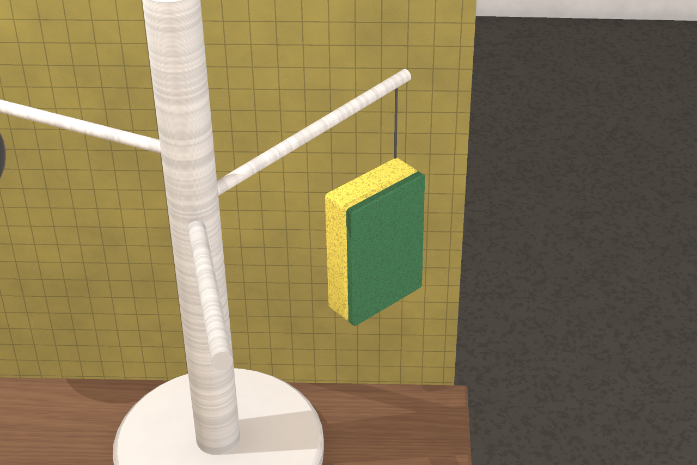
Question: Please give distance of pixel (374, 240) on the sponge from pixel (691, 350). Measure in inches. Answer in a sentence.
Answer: The distance is about 56.3 inches.

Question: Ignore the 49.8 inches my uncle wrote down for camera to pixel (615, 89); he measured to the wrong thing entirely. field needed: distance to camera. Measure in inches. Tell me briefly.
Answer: Estimated at 105.3 inches.

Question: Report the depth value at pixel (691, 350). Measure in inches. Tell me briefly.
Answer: 80.8 inches.

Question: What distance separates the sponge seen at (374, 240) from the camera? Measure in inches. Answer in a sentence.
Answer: It's roughly 29.1 inches from the lens.

